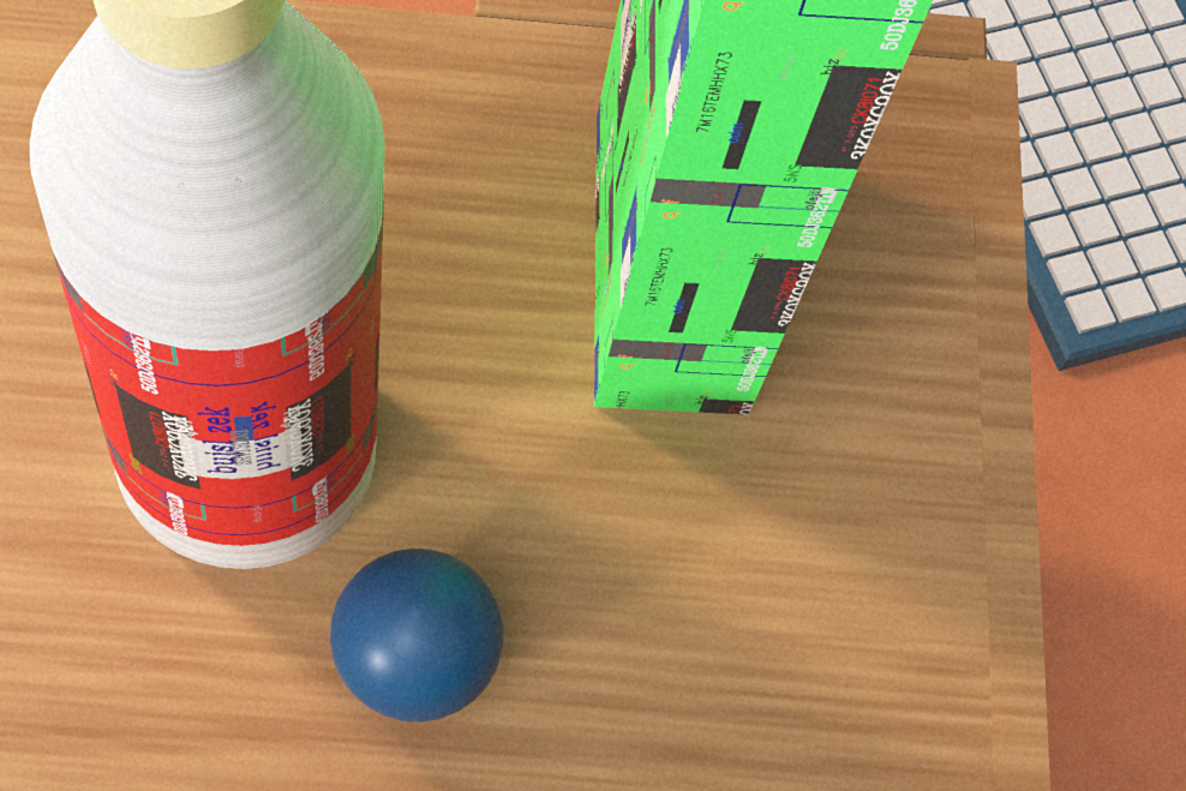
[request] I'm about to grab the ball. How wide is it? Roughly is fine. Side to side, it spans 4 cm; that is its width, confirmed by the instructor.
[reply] 4 cm
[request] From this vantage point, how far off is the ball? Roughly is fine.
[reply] around 44 cm
